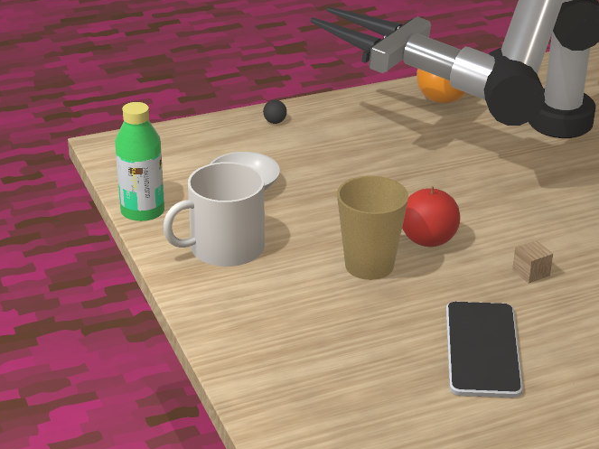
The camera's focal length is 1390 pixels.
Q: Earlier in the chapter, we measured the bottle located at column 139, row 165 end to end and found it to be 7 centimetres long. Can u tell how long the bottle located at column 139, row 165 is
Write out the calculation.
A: Actual size ≈ 7.0 cm (your figure)
So the length is 7.0 cm.
